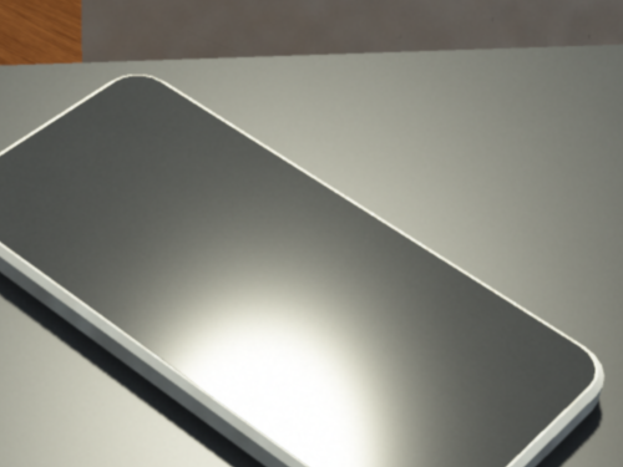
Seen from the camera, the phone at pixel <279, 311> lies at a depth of 16 in.
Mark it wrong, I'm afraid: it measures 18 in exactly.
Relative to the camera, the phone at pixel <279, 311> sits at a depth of 18 in.
